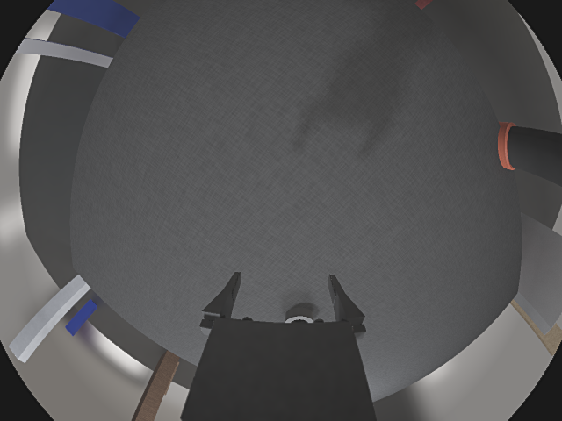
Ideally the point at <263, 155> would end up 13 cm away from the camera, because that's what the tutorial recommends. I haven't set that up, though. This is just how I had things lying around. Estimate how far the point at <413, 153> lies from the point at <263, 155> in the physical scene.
18.4 cm
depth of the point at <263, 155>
20.5 cm
